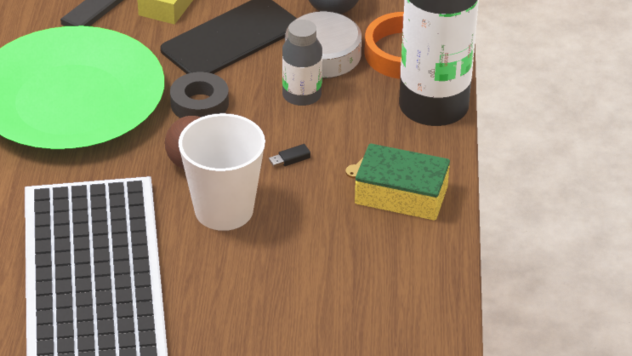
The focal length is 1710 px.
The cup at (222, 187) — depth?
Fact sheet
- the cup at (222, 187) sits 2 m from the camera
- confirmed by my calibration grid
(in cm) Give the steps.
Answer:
Depth ~ 200.0 cm (given)
So the depth is 200.0 cm.
